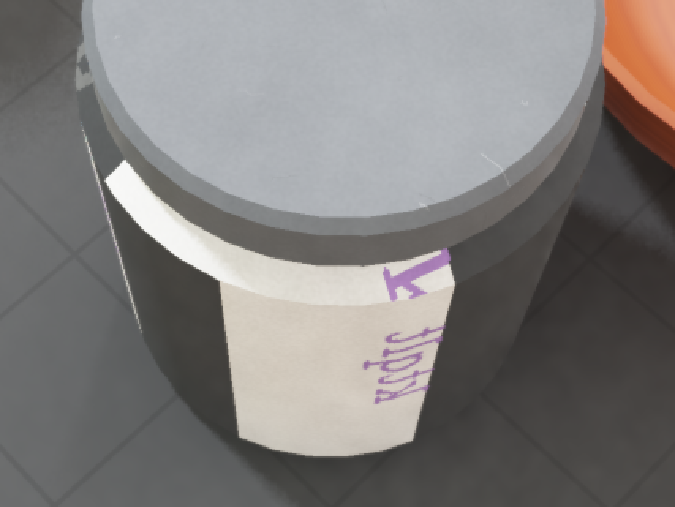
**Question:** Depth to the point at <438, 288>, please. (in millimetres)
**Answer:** 216

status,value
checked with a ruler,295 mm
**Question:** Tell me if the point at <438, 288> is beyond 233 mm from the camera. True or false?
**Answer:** true

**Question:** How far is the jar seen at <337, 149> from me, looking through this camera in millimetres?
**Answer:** 278

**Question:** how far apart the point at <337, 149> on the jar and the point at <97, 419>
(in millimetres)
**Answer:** 166

